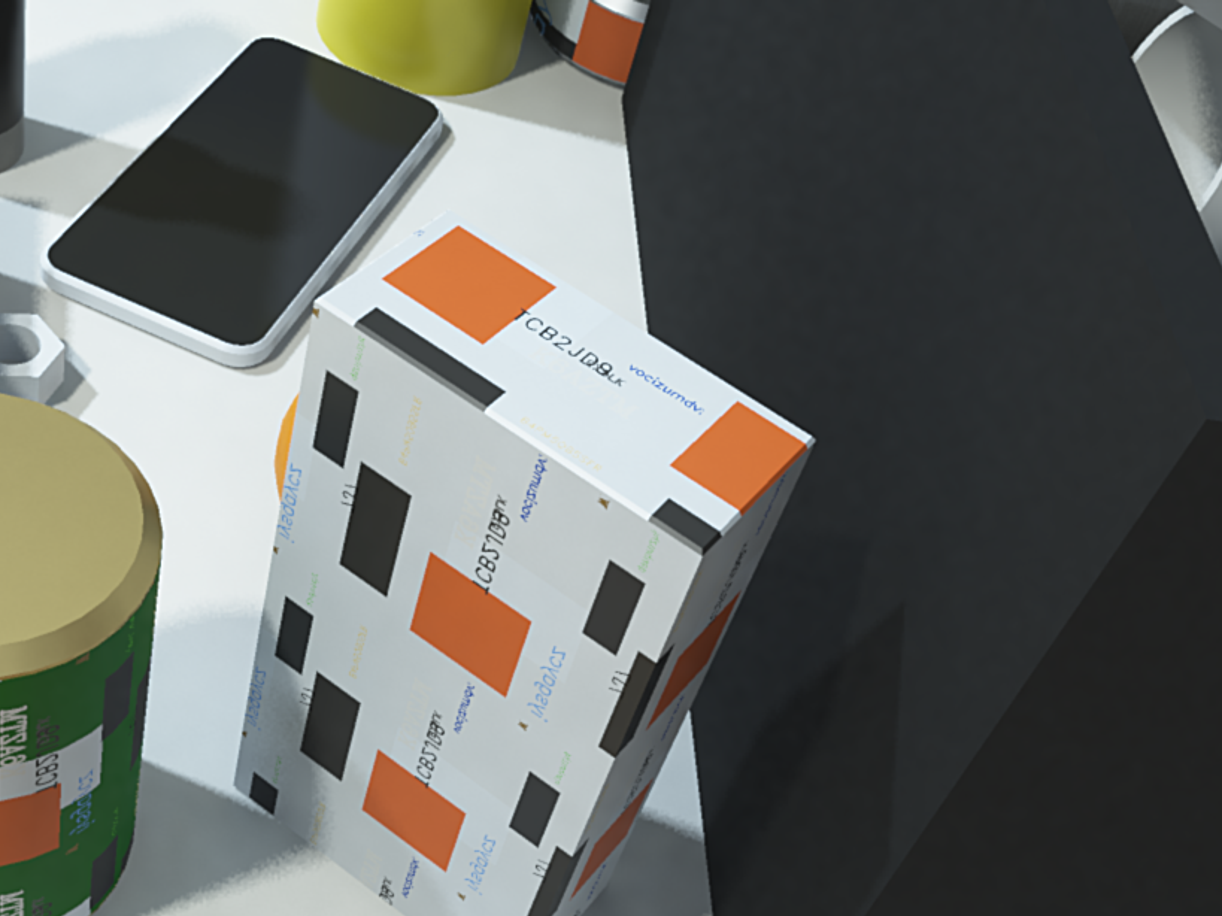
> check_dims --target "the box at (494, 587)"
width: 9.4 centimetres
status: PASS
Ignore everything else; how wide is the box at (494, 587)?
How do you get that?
Physical size = 9.4 cm (your figure)
There's nothing to calculate: the width is 9.4 cm.
